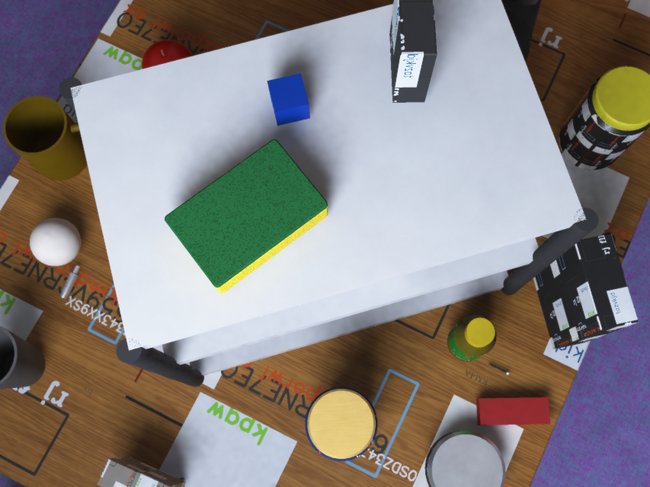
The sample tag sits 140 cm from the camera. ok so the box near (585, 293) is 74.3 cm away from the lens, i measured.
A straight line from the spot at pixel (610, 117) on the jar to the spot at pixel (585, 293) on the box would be 20.2 cm long.
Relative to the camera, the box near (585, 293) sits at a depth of 74.3 cm.
